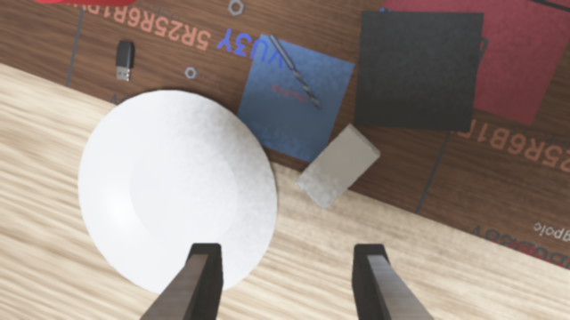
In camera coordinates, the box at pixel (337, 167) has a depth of 37 centimetres.
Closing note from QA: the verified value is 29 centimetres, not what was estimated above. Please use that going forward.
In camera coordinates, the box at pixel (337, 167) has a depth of 29 centimetres.
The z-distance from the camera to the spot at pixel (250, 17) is 30.9 centimetres.
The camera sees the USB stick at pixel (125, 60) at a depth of 32.5 centimetres.
